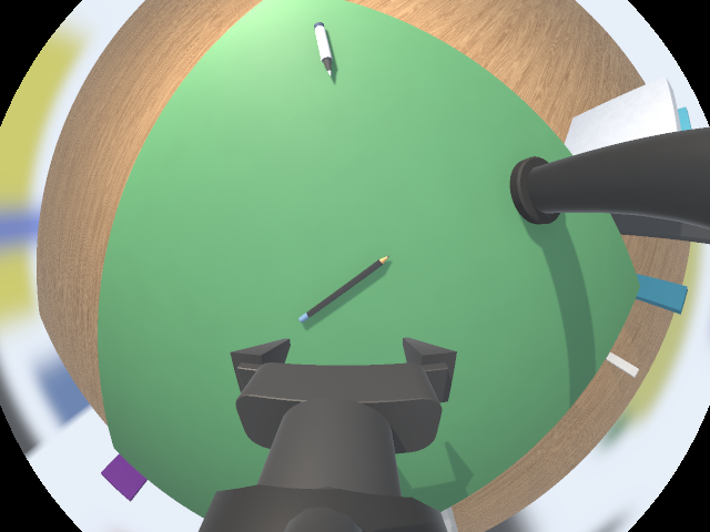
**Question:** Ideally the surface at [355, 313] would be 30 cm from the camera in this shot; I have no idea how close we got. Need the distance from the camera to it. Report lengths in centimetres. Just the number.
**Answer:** 27.4

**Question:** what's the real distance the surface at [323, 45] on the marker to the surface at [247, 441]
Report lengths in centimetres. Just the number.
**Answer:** 63.6

